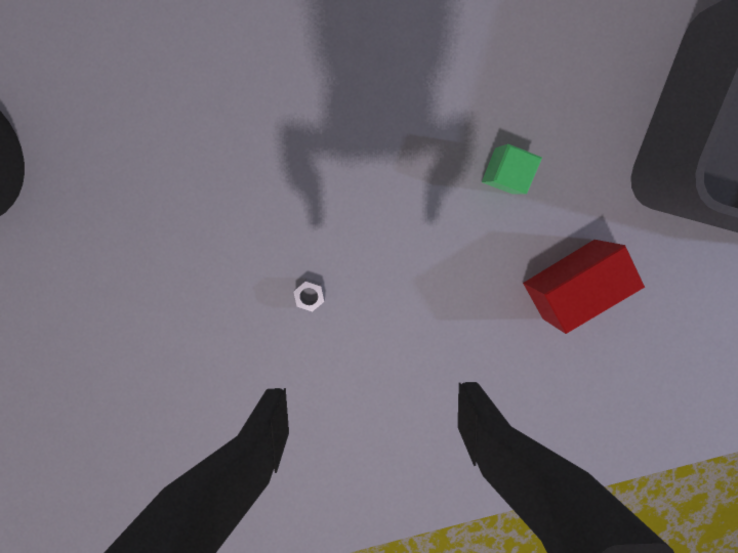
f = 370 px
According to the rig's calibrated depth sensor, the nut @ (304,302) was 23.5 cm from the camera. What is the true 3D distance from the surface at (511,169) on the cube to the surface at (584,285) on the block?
~8.1 cm.
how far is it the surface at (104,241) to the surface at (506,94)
~26.1 cm.
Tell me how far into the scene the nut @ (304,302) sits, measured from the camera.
23.5 cm.
